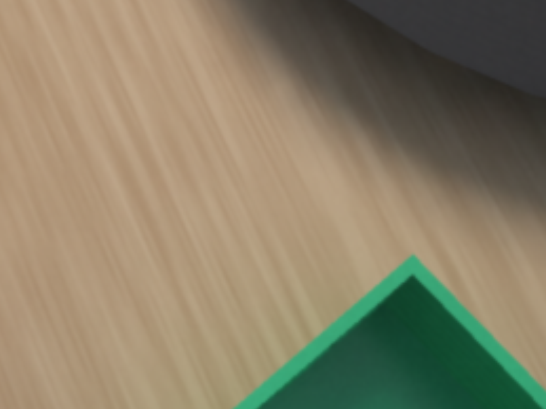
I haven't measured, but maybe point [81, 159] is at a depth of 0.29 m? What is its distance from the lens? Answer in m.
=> 0.186 m
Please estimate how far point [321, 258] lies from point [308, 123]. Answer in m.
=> 0.029 m
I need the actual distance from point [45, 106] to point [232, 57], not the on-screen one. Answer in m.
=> 0.041 m
